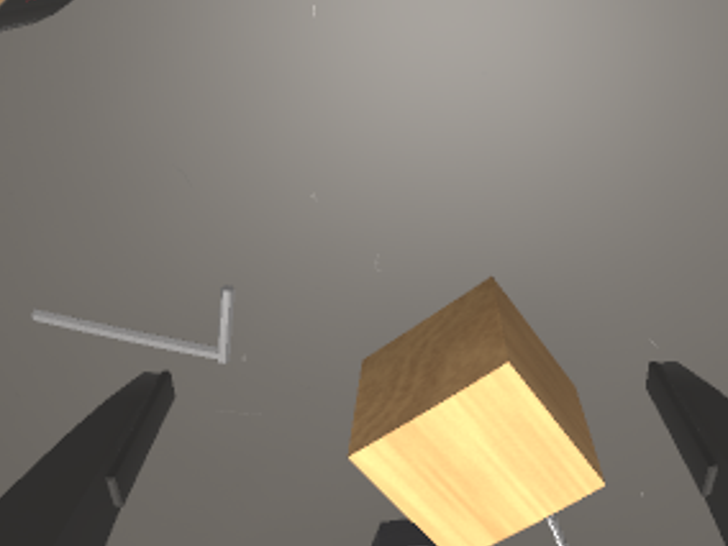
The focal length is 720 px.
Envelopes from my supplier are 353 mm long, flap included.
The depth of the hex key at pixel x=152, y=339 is 196 mm.
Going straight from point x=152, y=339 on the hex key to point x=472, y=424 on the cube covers 95 mm.
